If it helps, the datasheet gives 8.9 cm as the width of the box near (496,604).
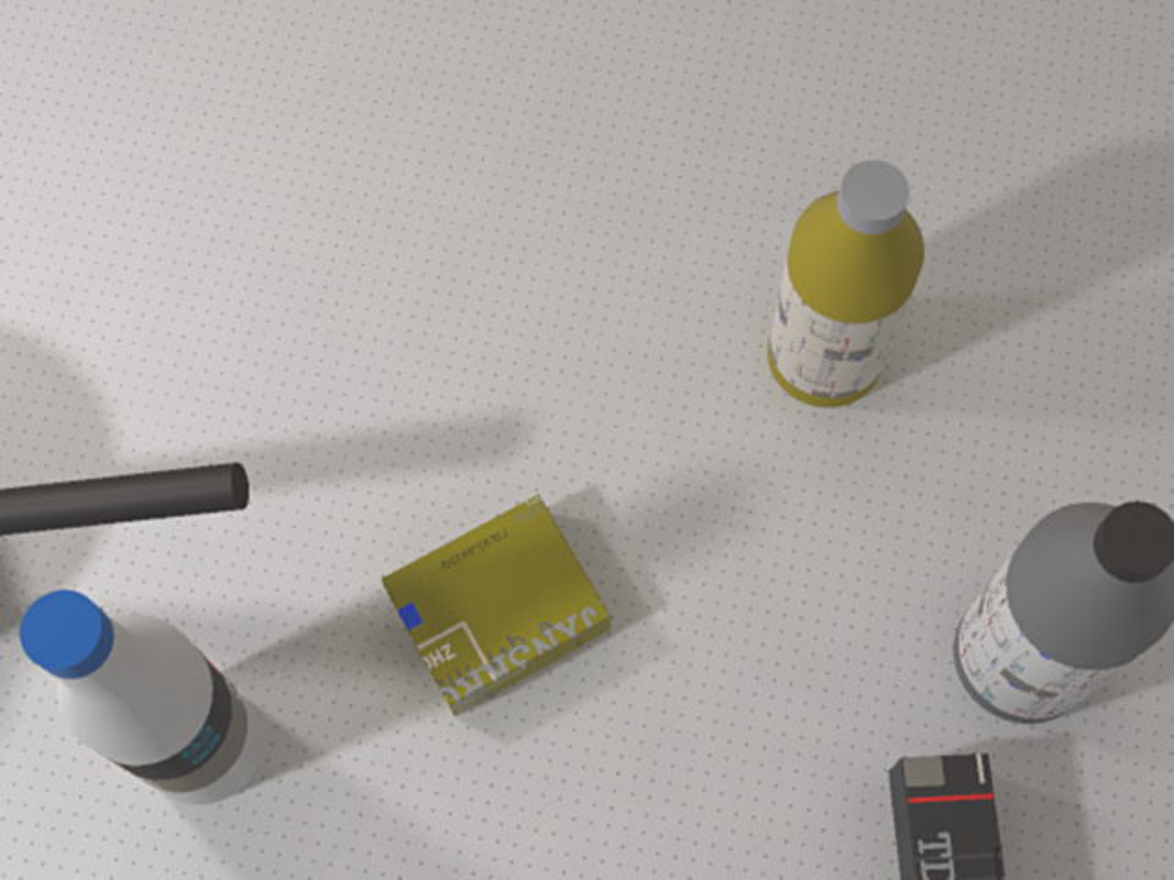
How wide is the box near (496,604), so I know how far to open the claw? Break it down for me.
True span = 8.9 cm, as given
There's nothing to calculate: the width is 8.9 cm.
